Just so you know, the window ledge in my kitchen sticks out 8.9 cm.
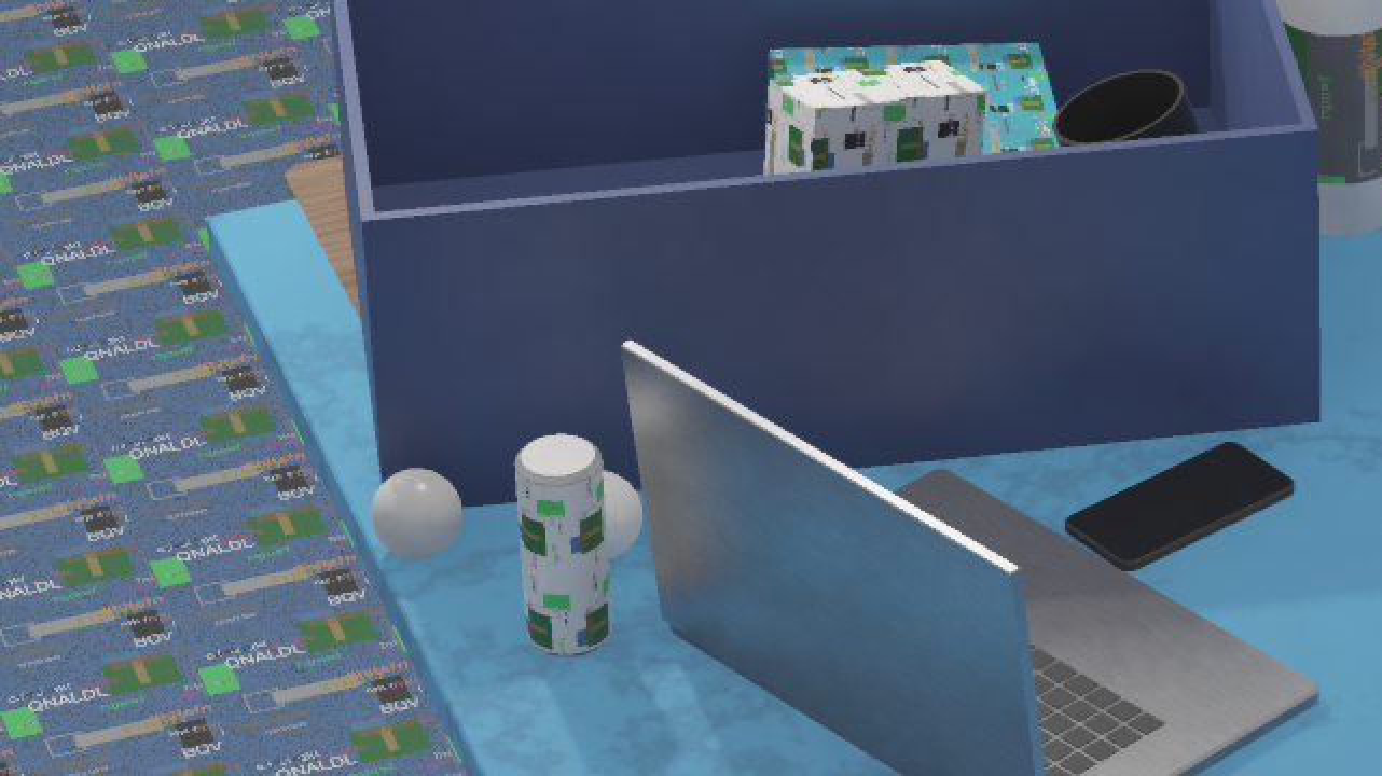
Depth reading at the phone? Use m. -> ~4.95 m
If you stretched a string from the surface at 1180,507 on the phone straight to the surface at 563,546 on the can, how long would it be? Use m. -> ~0.41 m
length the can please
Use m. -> ~0.14 m
